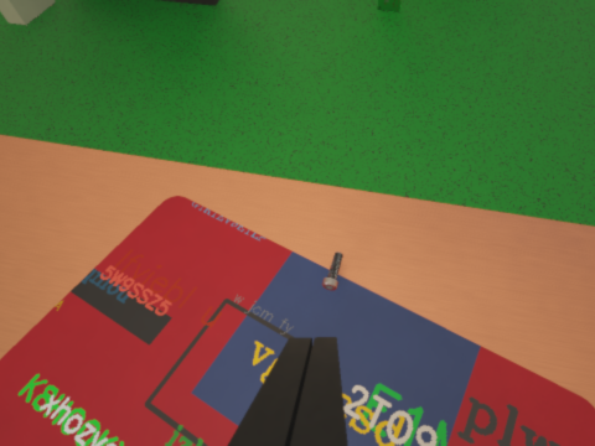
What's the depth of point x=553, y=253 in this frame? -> about 8.9 inches
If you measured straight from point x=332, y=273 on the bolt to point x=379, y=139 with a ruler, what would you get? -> about 46.8 inches
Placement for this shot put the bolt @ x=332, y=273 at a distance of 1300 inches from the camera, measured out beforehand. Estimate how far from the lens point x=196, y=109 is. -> about 59.3 inches
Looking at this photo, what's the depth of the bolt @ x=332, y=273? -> I think there's been a mix-up: it looks like 8.8 inches, not 1300 inches.
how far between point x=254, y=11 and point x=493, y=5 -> about 48.3 inches
